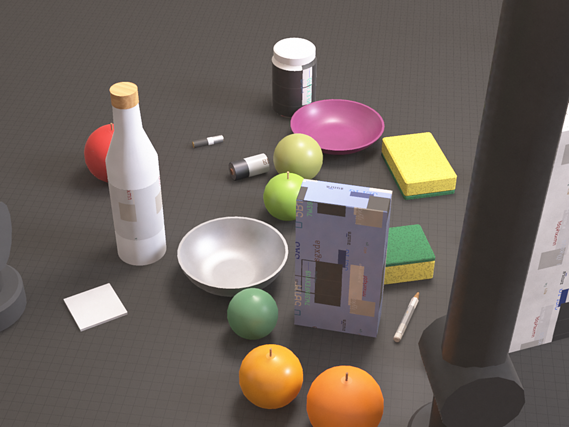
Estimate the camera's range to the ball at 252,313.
Approx. 103.5 cm

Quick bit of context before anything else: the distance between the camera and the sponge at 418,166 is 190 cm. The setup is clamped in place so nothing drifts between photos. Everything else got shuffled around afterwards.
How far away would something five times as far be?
950 cm

